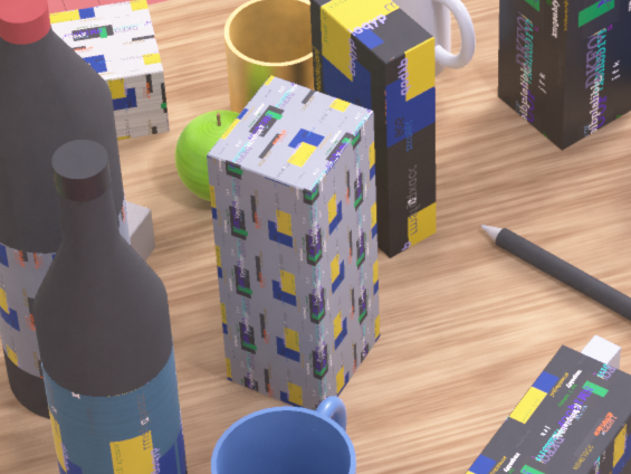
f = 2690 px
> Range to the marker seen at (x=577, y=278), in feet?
Roughly 5.8 ft.
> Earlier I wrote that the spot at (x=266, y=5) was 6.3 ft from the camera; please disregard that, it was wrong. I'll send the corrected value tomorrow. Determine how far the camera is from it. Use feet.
The depth is 6.1 ft.
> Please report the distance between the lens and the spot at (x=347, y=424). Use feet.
Looks like 5.6 ft.
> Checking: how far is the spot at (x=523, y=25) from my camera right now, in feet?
Roughly 6 ft.
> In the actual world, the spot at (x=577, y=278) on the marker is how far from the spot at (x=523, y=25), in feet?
About 0.6 ft apart.
